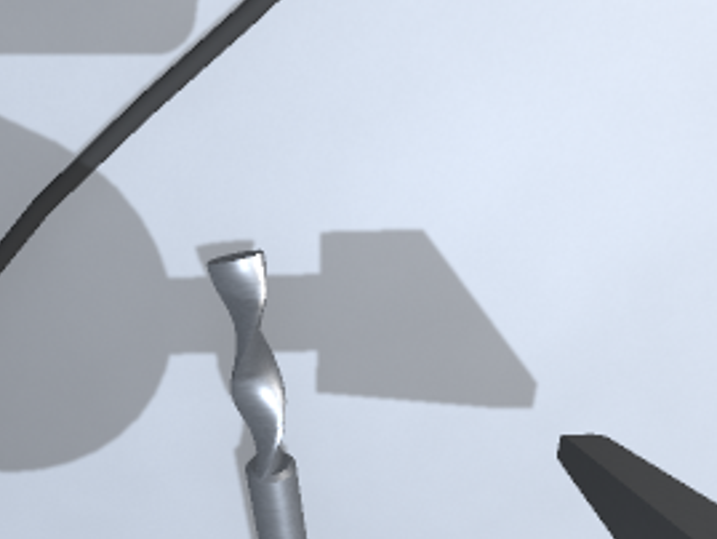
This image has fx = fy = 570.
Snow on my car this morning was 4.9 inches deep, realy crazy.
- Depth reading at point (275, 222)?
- Roughly 3.8 inches from the viewpoint.
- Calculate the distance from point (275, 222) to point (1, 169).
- 1.8 inches
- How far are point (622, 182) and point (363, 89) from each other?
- approx 1.8 inches
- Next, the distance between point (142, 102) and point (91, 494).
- Straight line: 3.1 inches.
